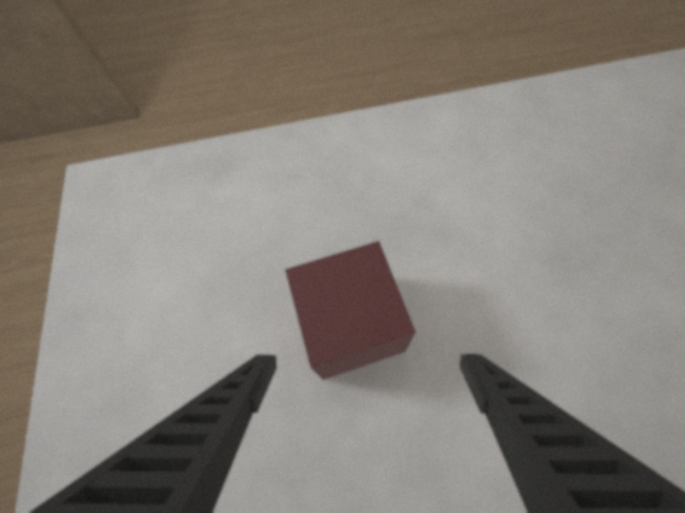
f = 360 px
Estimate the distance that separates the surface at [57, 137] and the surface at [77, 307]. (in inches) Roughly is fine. approx. 57 in
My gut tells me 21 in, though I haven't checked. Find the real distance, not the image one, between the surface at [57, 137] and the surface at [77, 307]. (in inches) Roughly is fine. approx. 57 in
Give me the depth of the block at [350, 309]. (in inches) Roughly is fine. approx. 7 in
